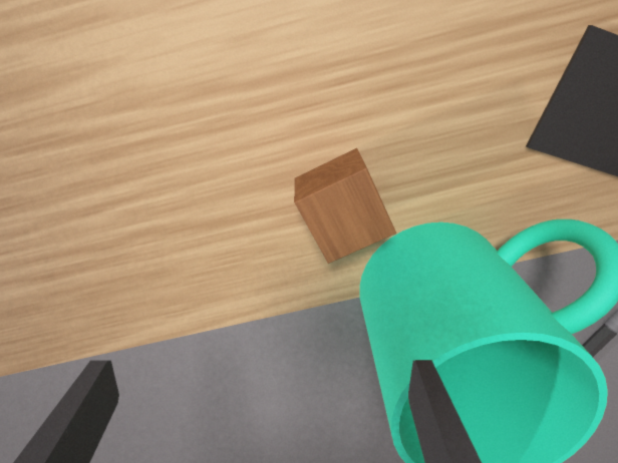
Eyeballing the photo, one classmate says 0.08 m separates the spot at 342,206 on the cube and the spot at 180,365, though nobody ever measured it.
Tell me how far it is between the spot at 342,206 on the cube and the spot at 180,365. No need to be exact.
Around 0.15 m, point to point.
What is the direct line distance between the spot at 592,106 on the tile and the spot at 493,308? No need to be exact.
~0.12 m
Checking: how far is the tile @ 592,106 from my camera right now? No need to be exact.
Its depth is about 0.2 m.
